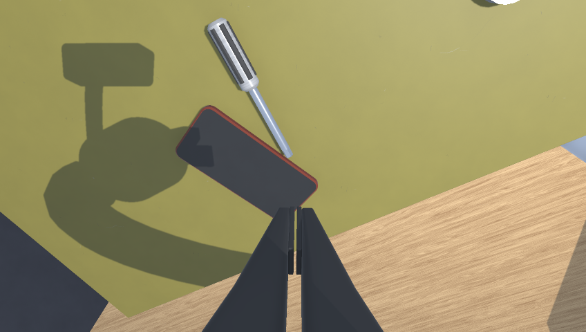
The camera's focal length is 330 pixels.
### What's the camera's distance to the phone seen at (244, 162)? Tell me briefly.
Seen from the camera, the phone seen at (244, 162) lies at a depth of 0.379 m.

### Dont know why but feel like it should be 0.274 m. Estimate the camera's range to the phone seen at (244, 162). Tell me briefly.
The distance from the camera to the phone seen at (244, 162) is 0.379 m.

